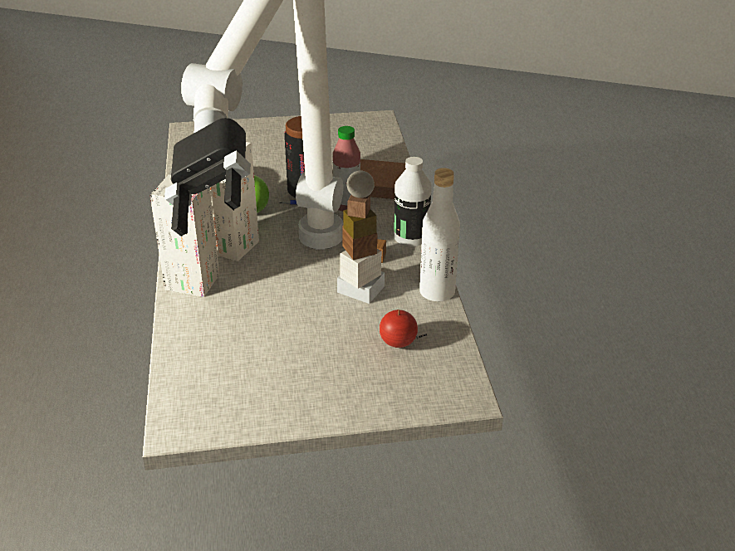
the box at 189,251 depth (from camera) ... 1.46 m
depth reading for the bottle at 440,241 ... 1.45 m
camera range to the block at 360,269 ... 1.47 m
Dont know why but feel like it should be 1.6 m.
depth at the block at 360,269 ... 1.47 m
